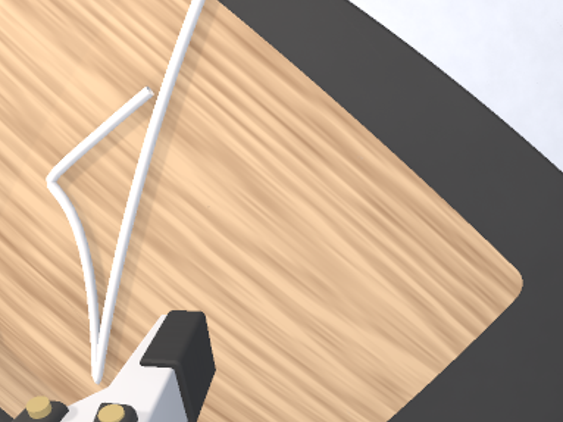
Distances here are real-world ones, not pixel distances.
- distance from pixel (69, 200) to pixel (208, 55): 11.1 cm
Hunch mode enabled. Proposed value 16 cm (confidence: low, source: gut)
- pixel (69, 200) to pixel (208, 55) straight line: 11.1 cm
